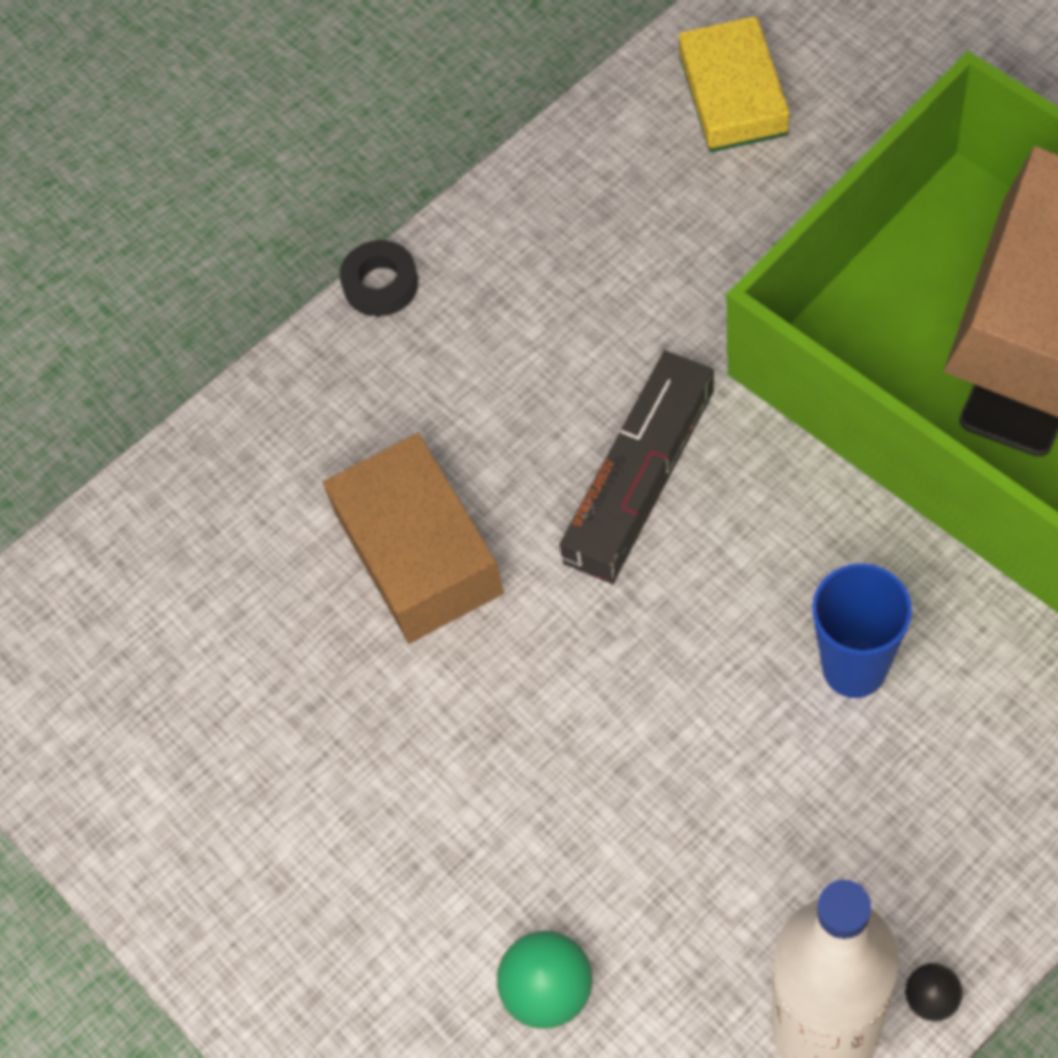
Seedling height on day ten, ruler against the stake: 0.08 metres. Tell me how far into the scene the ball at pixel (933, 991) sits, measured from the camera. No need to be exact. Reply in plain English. The camera sees the ball at pixel (933, 991) at a depth of 1.4 metres.
